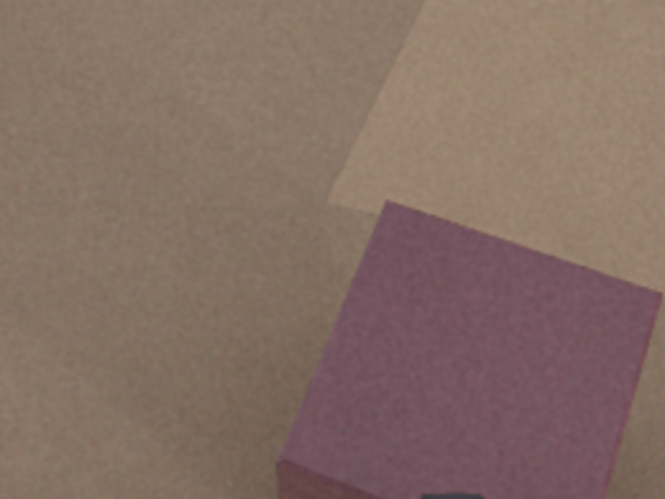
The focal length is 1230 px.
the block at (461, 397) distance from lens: 12.9 cm
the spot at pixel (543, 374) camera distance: 13 cm
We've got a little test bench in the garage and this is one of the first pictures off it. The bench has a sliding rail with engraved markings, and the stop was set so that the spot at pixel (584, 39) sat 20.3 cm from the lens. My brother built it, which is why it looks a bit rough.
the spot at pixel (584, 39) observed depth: 20.3 cm
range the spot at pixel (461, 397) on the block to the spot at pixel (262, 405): 4.5 cm
